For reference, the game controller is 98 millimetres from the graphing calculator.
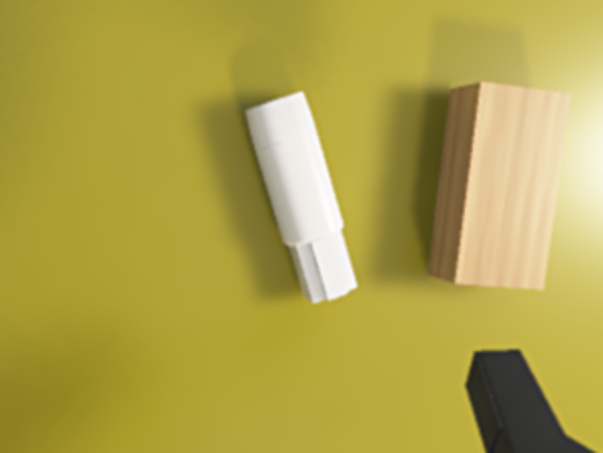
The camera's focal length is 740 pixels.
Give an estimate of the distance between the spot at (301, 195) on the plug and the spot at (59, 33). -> 66 millimetres
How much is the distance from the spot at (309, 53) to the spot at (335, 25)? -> 10 millimetres
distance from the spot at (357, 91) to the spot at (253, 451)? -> 95 millimetres
